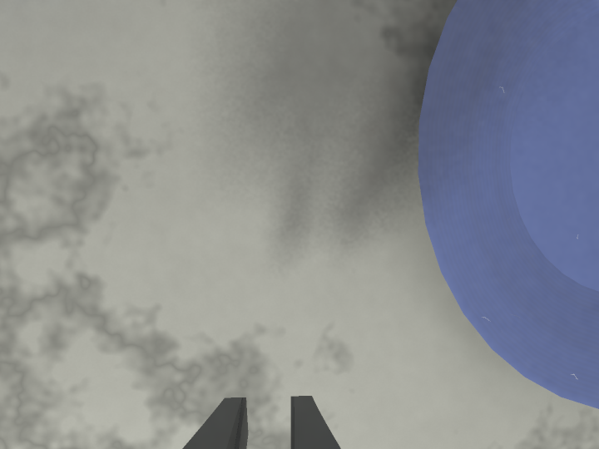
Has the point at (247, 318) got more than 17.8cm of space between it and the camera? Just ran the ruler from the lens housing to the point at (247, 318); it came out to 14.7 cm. no
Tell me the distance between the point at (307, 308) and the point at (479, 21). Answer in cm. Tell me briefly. 10.8cm
